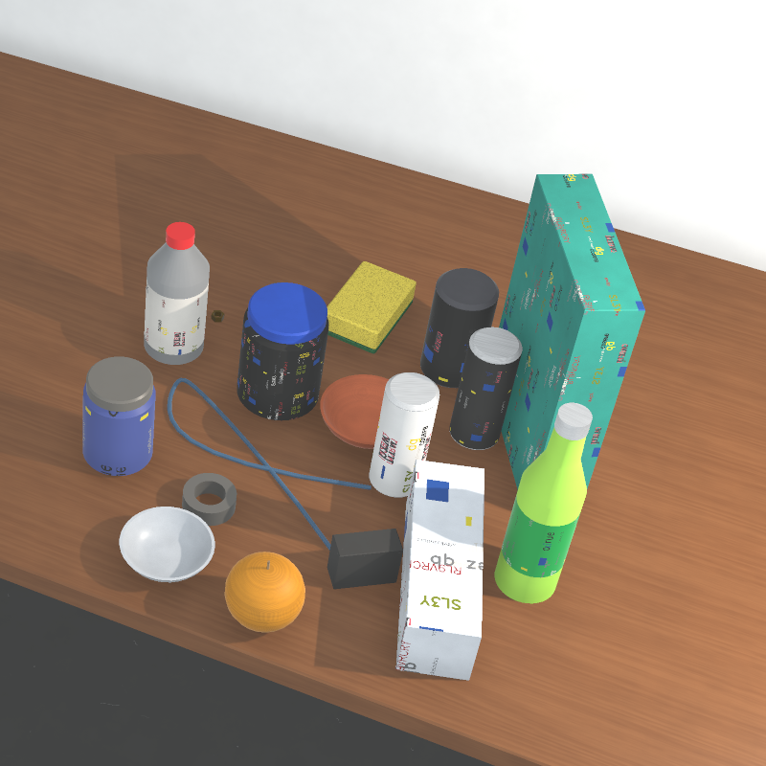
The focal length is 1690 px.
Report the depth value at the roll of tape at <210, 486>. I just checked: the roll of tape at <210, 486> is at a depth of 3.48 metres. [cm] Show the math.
Distance from the camera ≈ 348.0 cm (your figure)
No estimate is needed, so the answer is 348.0 cm.
